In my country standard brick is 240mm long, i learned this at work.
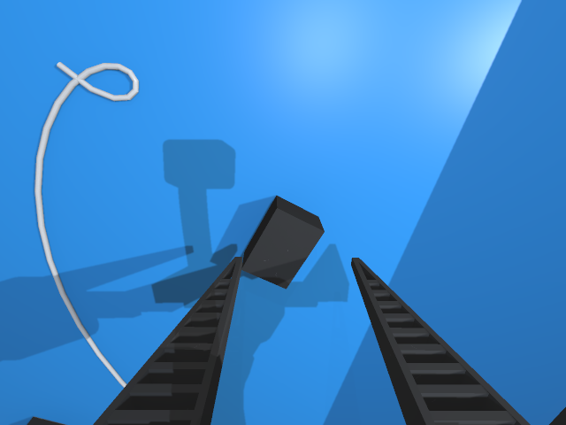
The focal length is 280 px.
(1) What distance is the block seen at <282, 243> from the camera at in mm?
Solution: ~180mm
